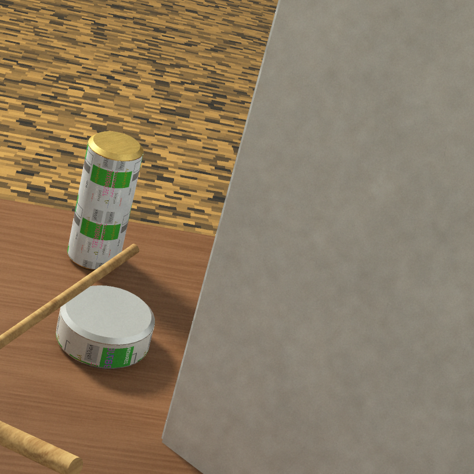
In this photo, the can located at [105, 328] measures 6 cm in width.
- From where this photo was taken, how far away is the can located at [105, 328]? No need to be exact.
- around 70 cm
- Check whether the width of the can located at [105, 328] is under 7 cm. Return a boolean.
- true
